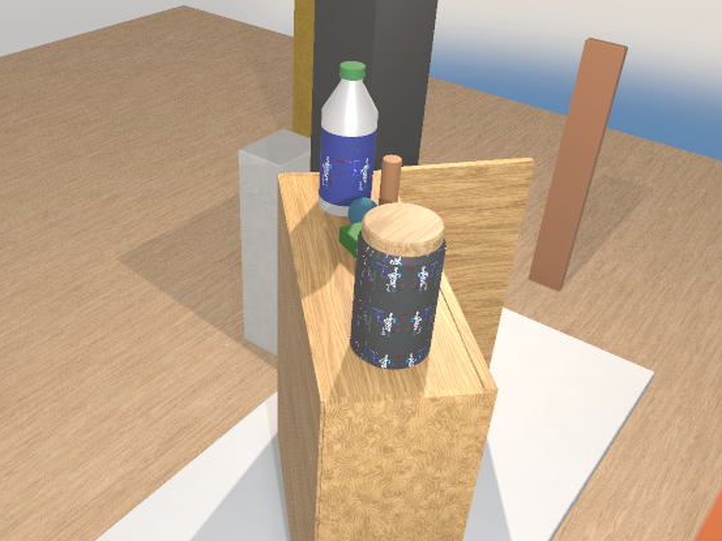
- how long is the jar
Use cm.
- Roughly 16 cm at its longest.
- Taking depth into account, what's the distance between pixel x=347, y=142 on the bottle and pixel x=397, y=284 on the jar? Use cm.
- 31 cm or so.
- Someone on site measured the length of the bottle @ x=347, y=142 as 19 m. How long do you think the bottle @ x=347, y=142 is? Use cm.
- About 19 cm, going by the photo. Is 19 m a typo?
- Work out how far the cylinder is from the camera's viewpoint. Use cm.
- Depth: 98 cm.
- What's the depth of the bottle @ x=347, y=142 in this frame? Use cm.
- Maybe 94 cm.
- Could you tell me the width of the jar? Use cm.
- My estimate is 8 cm.
